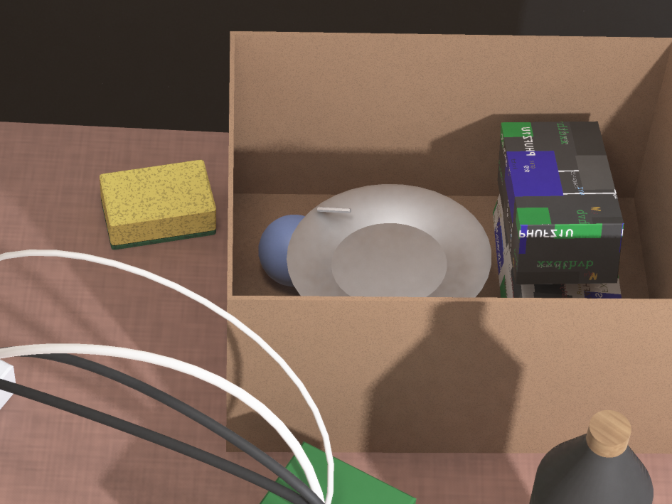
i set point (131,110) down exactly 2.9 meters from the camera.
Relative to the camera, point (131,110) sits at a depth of 2.9 meters.
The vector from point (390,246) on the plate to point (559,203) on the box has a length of 0.19 meters.
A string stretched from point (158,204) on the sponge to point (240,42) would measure 0.22 meters.
